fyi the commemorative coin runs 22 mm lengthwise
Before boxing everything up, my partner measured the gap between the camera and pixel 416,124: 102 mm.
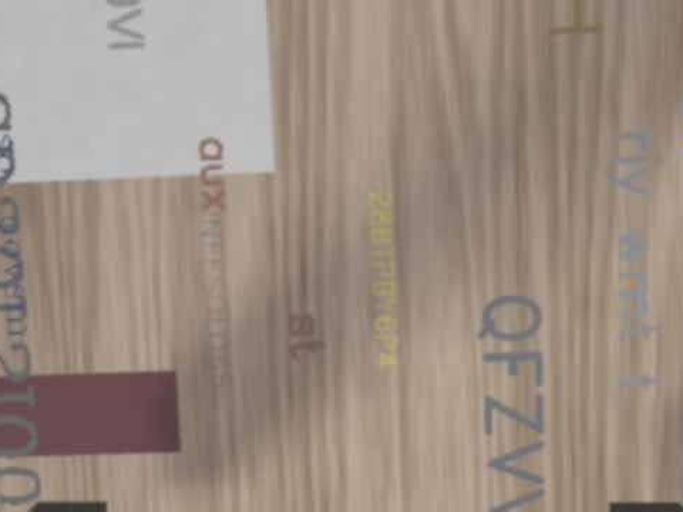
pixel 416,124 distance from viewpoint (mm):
102
